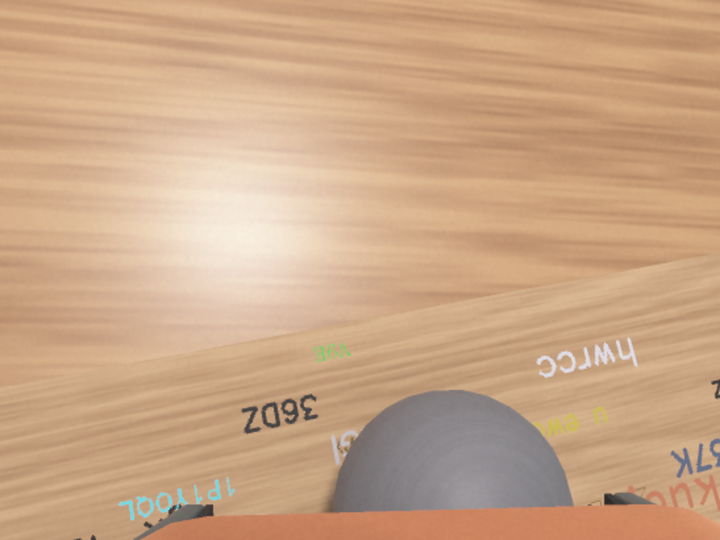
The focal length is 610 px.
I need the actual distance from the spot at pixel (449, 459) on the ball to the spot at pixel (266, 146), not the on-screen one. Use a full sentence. Taking depth into account, the spot at pixel (449, 459) on the ball and the spot at pixel (266, 146) are 12.8 centimeters apart.
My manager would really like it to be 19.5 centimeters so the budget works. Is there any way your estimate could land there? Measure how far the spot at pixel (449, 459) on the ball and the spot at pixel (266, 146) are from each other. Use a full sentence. Measured point to point, the spot at pixel (449, 459) on the ball and the spot at pixel (266, 146) are 12.8 centimeters apart.
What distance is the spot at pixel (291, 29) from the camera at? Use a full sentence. In camera coordinates, the spot at pixel (291, 29) has a depth of 23.2 centimeters.
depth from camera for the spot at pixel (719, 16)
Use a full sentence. The spot at pixel (719, 16) has a depth from the camera of 27.3 centimeters.
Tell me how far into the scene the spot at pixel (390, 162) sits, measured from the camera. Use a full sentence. Seen from the camera, the spot at pixel (390, 162) lies at a depth of 22.8 centimeters.
